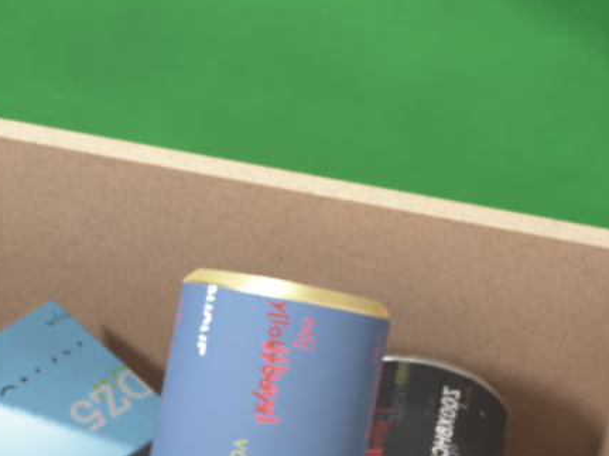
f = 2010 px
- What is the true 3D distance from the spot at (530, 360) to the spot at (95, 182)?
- About 0.173 meters.
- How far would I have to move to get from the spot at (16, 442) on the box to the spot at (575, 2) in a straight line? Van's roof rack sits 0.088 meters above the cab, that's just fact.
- About 0.406 meters.
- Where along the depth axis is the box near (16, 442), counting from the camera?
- About 0.688 meters.
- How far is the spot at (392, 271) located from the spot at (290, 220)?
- About 0.042 meters.
